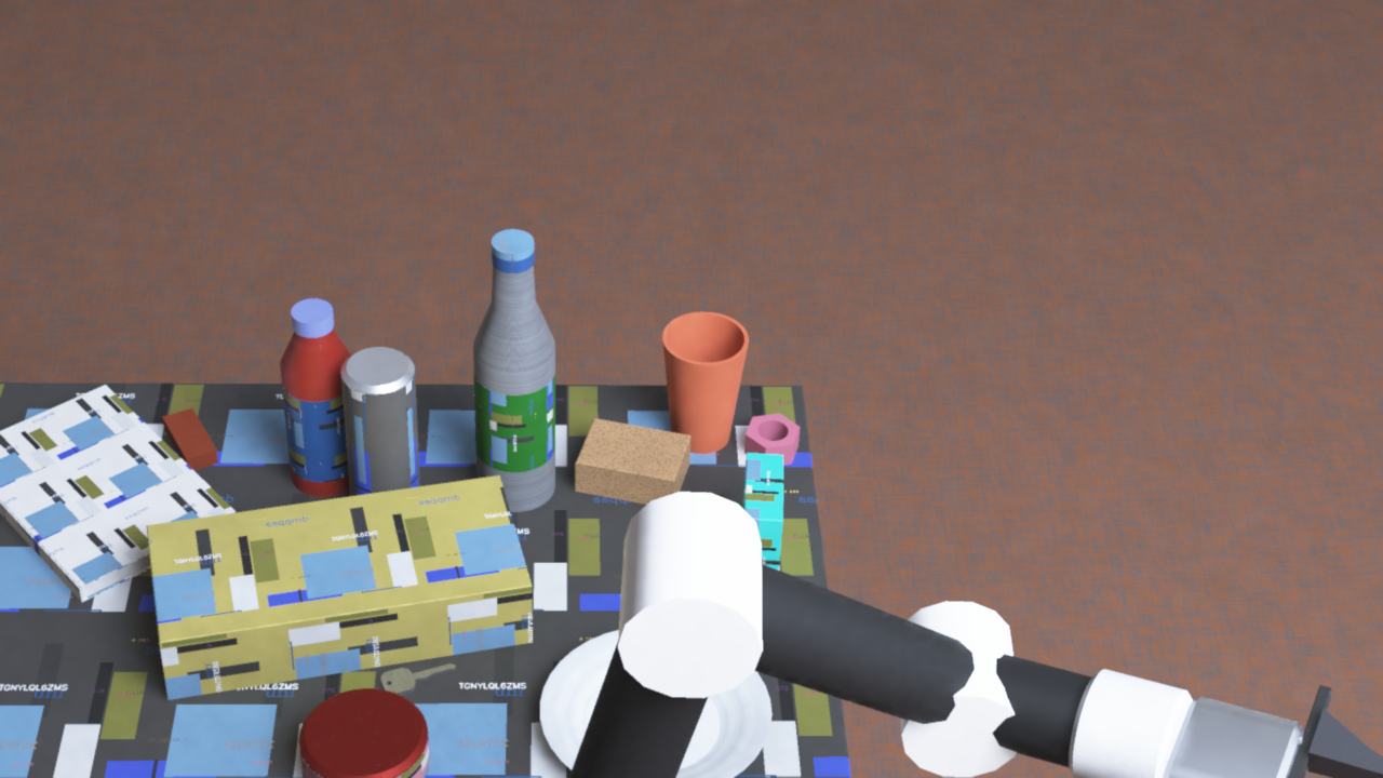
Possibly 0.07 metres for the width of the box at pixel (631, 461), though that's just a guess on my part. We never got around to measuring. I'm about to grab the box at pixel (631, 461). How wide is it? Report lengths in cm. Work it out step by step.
Distance from the camera: about 173.4 cm
Endpoints: (580, 453), (685, 473)
Apparent span = sqrt((685 - 580)^2 + (473 - 453)^2) = 107 px
Focal length: about 2280 px
True span = distance from the camera * apparent span / focal length = 173.4 * 107 / 2280 = 8.1 cm
